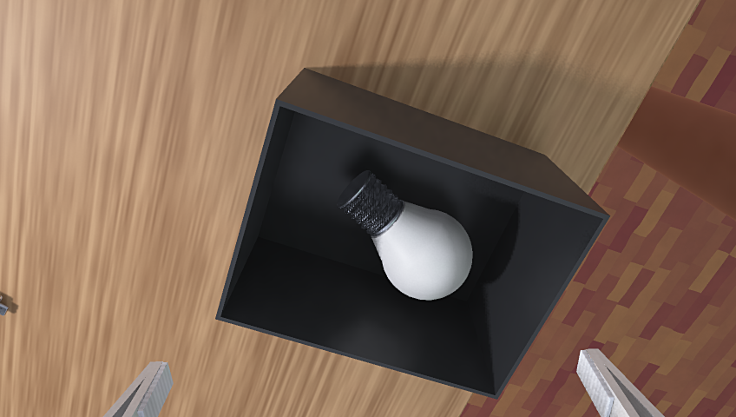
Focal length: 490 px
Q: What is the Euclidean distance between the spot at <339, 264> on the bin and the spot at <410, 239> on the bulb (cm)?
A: 6.7 centimeters
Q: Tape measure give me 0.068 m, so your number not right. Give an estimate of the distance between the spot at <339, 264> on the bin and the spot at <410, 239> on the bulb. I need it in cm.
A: 6.8 centimeters
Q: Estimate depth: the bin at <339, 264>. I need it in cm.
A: 30.3 centimeters
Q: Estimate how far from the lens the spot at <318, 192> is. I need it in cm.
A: 28.7 centimeters
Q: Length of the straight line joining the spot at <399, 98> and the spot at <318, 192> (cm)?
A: 7.2 centimeters
